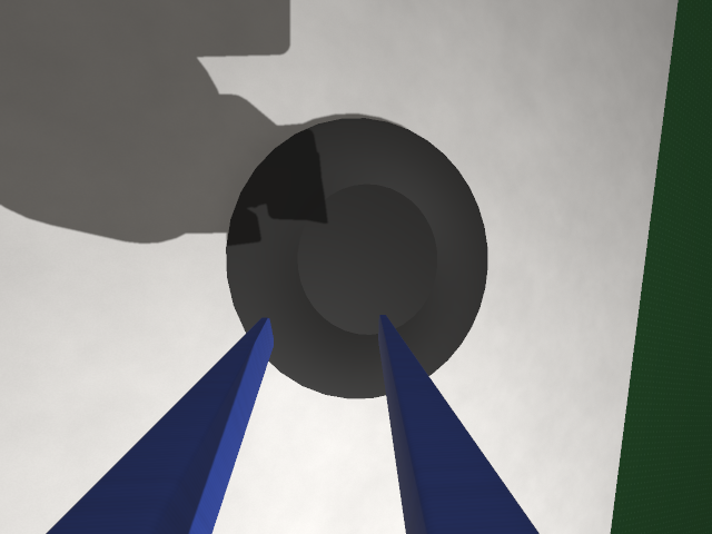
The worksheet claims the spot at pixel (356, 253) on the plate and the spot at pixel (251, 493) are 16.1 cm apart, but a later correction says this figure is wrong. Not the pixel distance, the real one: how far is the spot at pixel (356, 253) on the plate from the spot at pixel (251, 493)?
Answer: Approx. 18.8 cm
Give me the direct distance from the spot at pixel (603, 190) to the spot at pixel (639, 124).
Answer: Approx. 11.4 cm
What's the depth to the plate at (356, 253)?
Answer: Approx. 19.7 cm
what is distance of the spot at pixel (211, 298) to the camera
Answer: Approx. 16.9 cm
